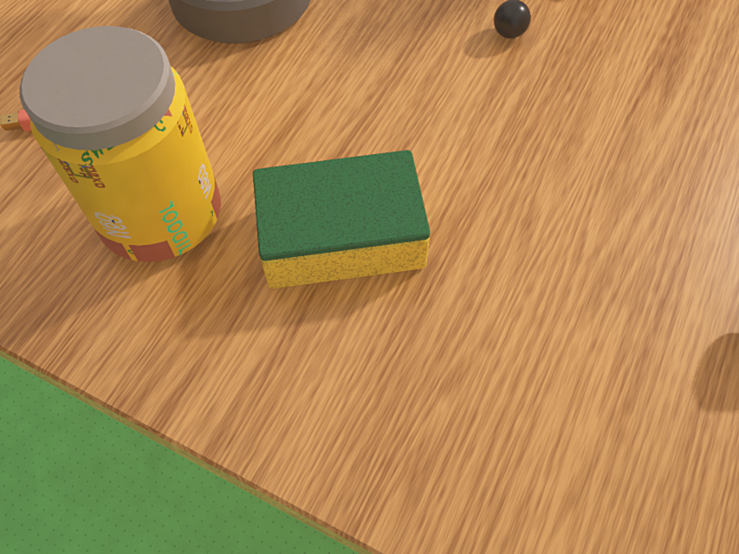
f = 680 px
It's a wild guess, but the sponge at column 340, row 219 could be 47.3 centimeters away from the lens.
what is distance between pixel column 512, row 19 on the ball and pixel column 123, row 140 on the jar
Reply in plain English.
My estimate is 28.3 centimeters.
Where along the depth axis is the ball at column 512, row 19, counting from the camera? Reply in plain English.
Somewhere near 46.3 centimeters.
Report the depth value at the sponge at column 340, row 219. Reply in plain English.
Estimated at 36.4 centimeters.
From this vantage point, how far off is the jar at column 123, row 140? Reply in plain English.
About 30.9 centimeters.
